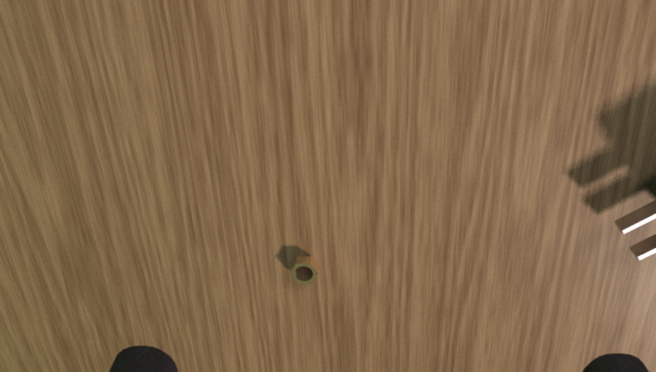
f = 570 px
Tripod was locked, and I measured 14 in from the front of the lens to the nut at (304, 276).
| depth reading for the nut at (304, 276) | 14 in |
